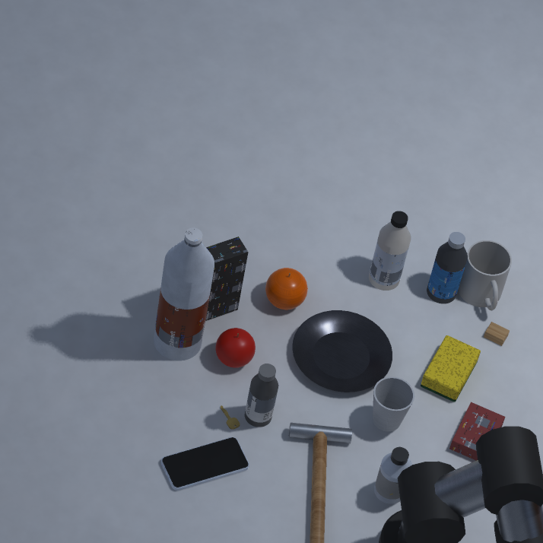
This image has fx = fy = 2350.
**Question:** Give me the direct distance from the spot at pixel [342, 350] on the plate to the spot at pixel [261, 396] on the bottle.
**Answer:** 26 cm.

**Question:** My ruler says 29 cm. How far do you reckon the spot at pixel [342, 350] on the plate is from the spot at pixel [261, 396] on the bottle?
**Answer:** 29 cm.

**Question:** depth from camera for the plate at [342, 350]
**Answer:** 488 cm.

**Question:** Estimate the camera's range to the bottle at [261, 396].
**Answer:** 466 cm.

